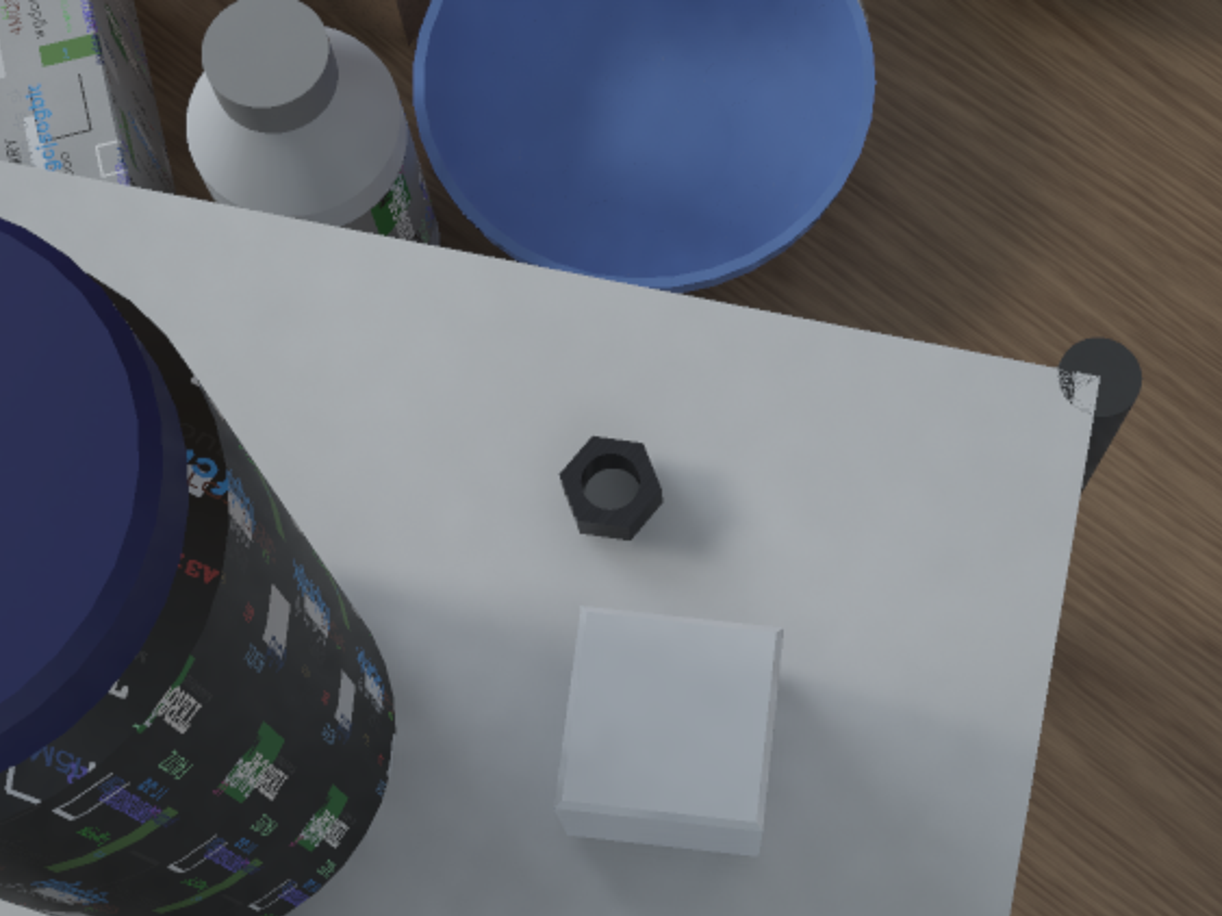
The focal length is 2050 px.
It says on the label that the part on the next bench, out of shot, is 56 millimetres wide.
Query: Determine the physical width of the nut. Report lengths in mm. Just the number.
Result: 16
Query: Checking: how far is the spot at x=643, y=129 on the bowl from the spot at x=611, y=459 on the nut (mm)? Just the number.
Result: 251
